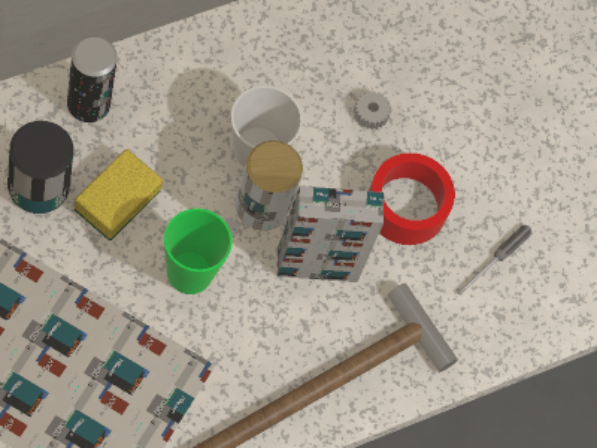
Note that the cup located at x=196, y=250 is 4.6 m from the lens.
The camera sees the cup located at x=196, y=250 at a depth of 4.6 m.
